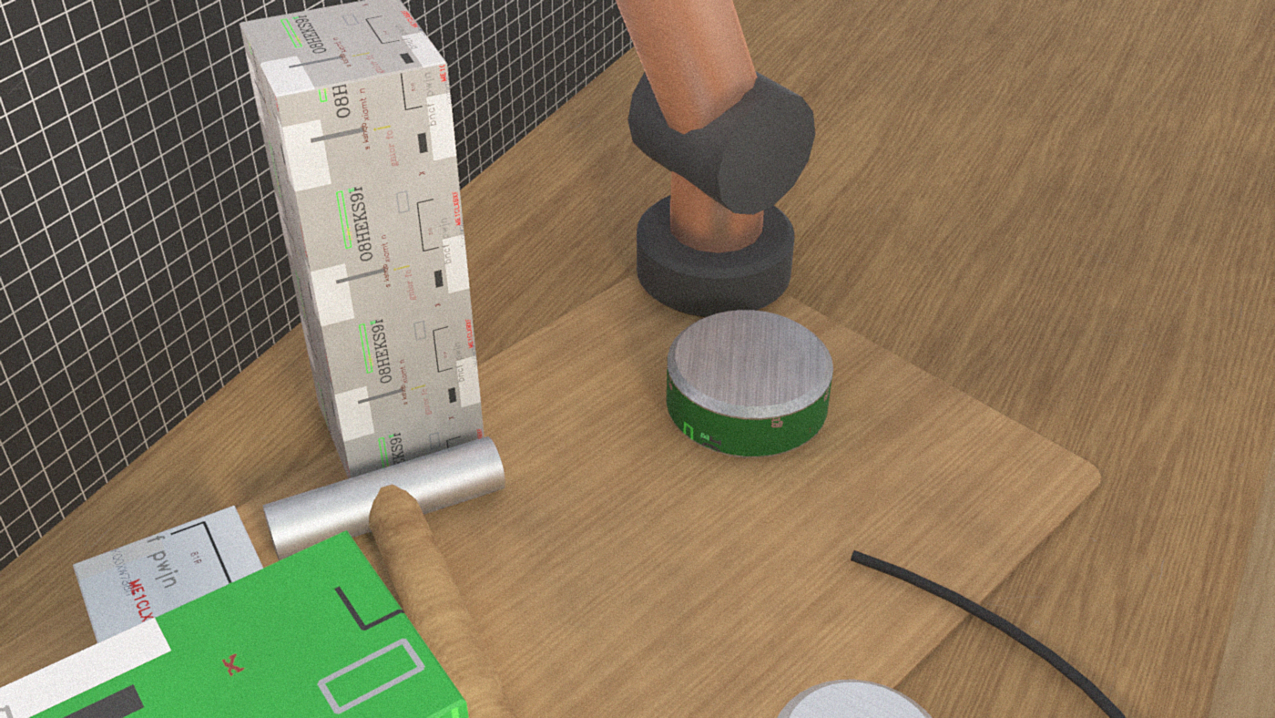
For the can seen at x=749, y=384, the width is 8.1 cm.
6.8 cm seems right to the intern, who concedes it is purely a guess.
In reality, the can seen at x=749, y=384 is 8.1 cm wide.
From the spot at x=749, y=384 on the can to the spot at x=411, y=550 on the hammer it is 18.6 cm.
